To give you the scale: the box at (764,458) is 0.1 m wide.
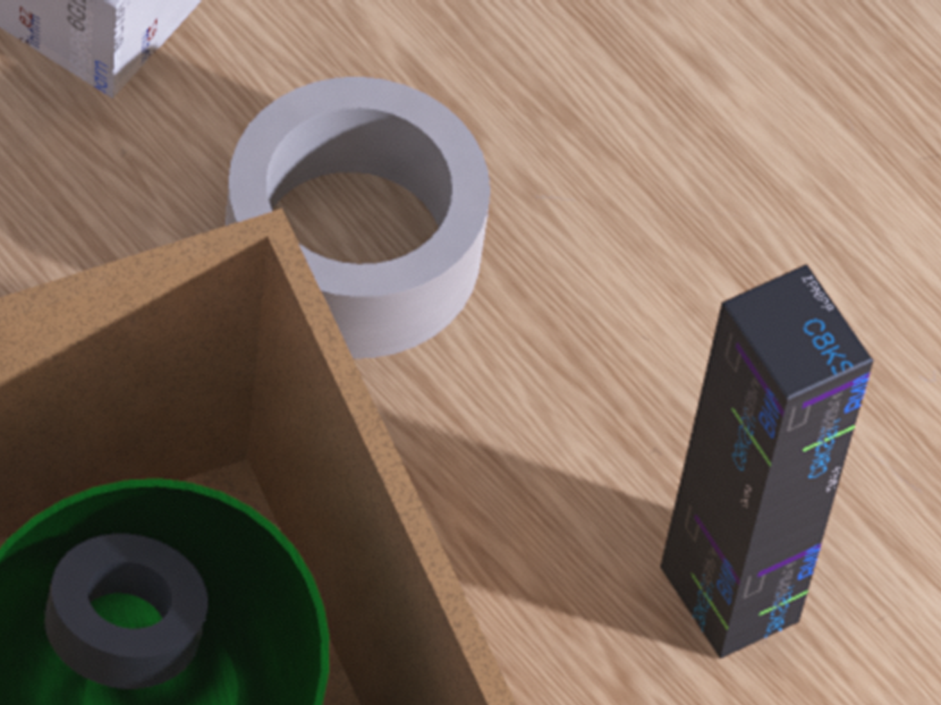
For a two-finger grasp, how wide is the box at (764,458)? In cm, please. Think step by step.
Actual size = 10.0 cm (as stated)
No estimate is needed, so the answer is 10.0 cm.
